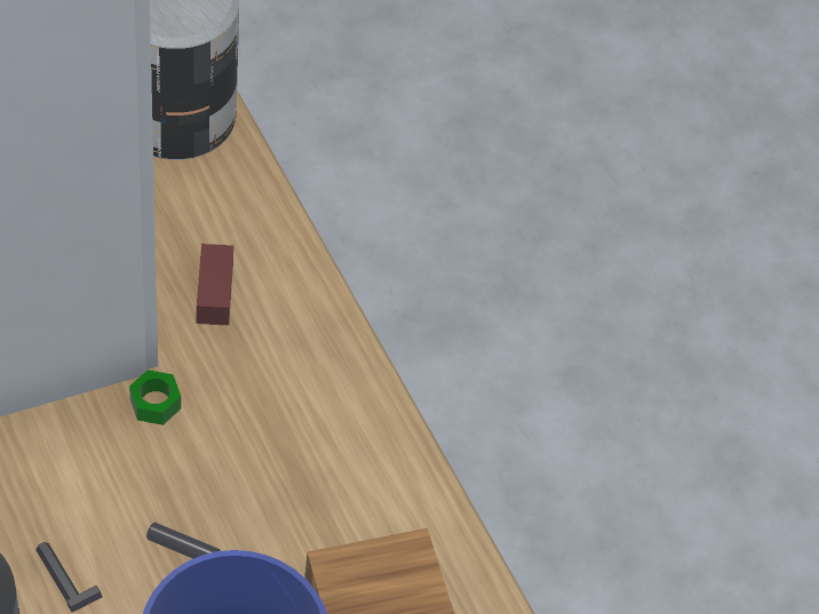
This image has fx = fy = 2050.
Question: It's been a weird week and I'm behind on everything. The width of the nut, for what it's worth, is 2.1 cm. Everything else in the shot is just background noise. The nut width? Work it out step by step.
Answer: Actual size = 2.1 cm (as stated)
No estimate is needed, so the answer is 2.1 cm.
